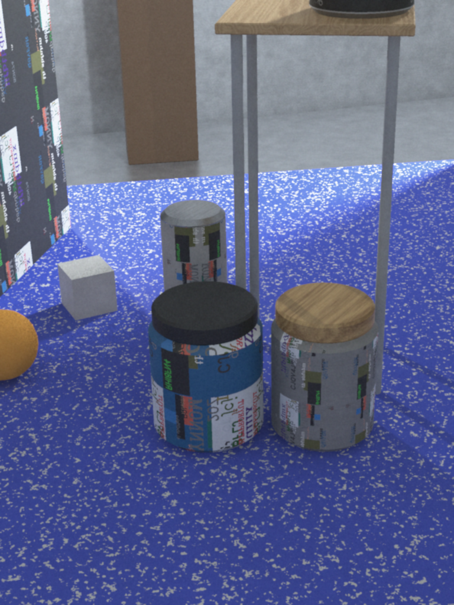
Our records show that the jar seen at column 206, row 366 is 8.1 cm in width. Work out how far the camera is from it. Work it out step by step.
True size = 8.1 cm (your figure)
Edge pixels: (150, 367), (263, 366)
Apparent size = √((263 - 150)² + (367 - 366)²) = 113 px
Focal length ≈ 990 px
Distance = focal length × true size / apparent size = 990 × 8.1 / 113 = 71.0 cm
